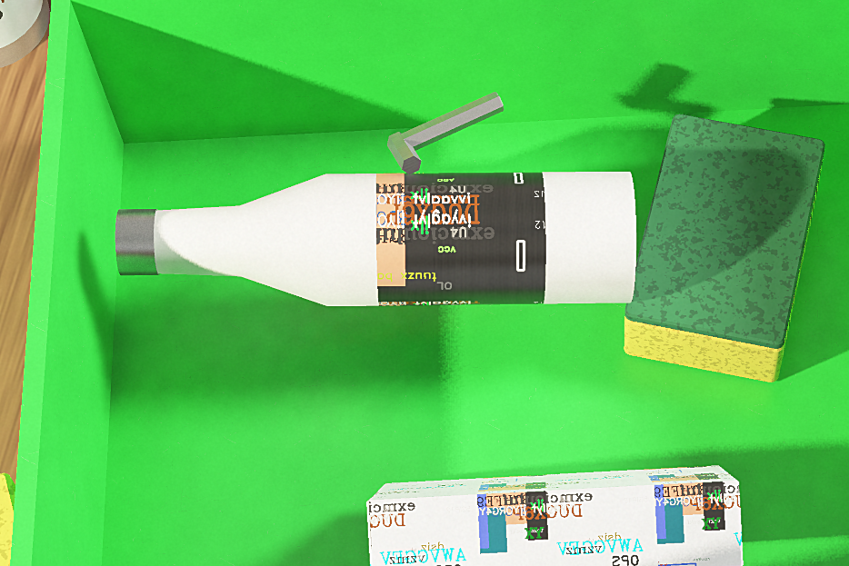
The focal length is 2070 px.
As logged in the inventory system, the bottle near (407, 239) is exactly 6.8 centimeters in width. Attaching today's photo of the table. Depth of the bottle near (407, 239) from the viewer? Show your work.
Physical size = 6.8 cm (given)
Edge pixels: (375, 174), (376, 306)
Apparent size = sqrt((376 - 375)^2 + (306 - 174)^2) = 132 px
Depth = focal length * physical size / apparent size = 2070 * 6.8 / 132 = 106.6 cm
